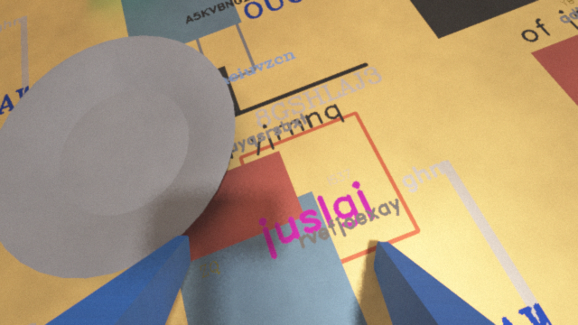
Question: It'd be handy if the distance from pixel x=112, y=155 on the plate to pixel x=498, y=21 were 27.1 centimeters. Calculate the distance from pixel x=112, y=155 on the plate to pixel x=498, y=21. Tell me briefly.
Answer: Straight line: 26.7 centimeters.

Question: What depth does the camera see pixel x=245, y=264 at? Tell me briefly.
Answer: Somewhere near 15.4 centimeters.

